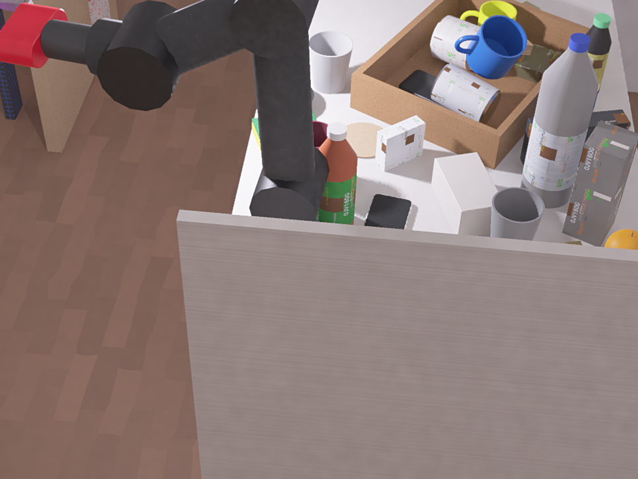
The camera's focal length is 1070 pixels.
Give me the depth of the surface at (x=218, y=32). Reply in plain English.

Looks like 1.36 m.

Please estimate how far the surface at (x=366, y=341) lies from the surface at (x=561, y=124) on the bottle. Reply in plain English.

The distance is about 0.49 m.

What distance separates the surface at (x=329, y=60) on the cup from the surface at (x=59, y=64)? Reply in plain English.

Somewhere around 1.41 m.

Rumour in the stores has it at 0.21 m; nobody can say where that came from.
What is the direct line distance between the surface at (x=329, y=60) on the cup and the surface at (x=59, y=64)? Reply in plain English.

Looks like 1.41 m.

